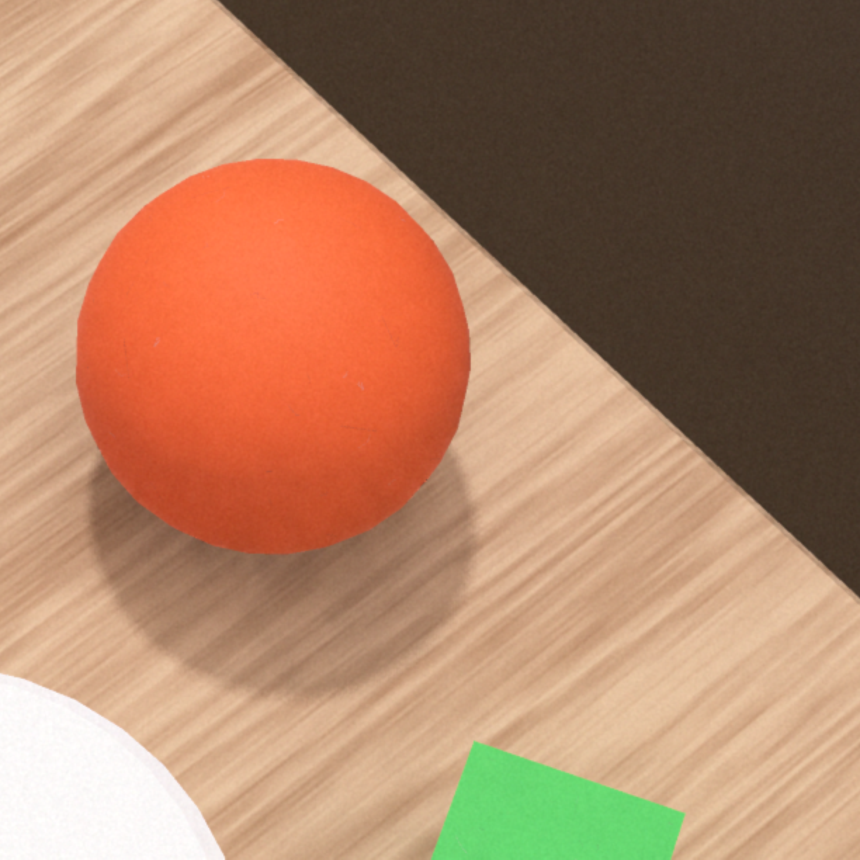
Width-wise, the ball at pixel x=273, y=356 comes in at 55mm.
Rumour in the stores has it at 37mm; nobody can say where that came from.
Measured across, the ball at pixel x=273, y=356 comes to 55mm.
